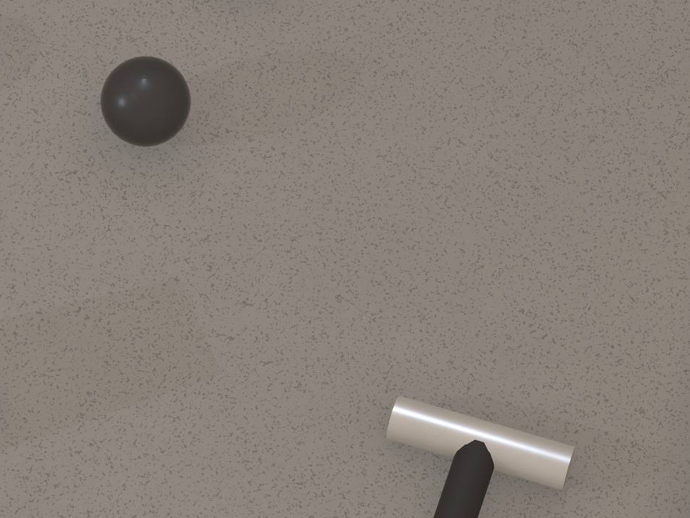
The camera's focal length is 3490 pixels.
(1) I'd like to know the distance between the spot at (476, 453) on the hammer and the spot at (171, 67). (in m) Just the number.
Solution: 0.32
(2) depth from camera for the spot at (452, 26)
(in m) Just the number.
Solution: 2.25
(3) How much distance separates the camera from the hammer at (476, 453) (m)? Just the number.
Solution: 2.07
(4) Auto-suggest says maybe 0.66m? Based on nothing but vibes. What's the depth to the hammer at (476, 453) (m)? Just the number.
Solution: 2.07
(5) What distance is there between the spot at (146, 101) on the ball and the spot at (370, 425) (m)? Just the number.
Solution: 0.25
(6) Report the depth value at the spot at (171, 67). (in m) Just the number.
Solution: 2.18
